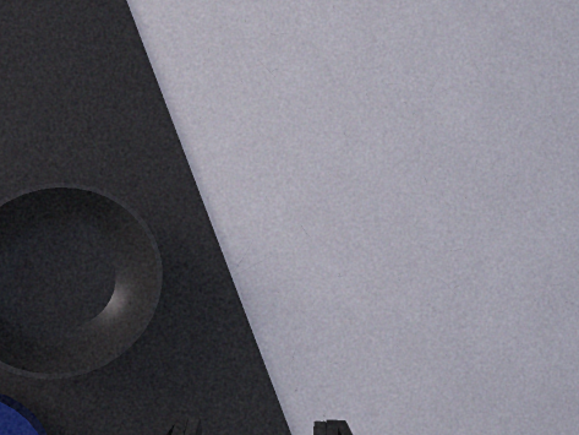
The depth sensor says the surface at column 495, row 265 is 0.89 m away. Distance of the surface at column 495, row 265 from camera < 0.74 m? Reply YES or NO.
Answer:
NO
